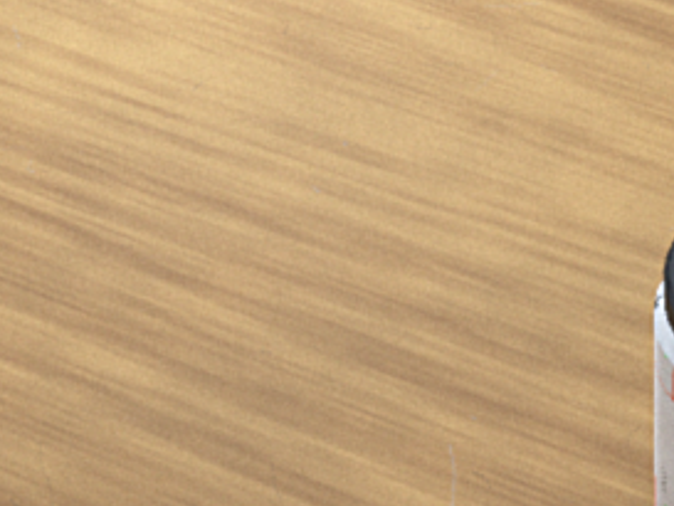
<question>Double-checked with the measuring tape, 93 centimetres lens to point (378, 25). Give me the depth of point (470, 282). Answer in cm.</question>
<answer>83.9</answer>
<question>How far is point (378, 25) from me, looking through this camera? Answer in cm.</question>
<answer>93</answer>
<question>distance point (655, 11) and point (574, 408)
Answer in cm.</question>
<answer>19</answer>
